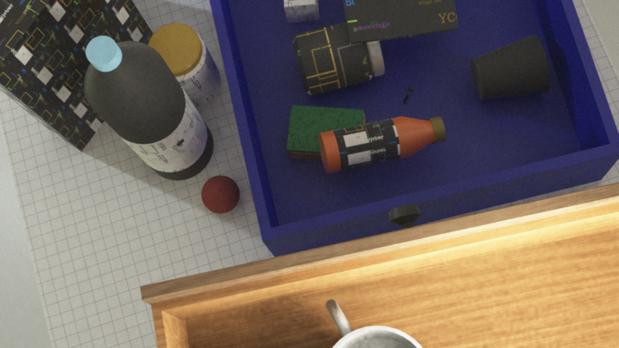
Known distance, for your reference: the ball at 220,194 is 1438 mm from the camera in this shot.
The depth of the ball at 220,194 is 1438 mm.
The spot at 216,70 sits 1513 mm from the camera.
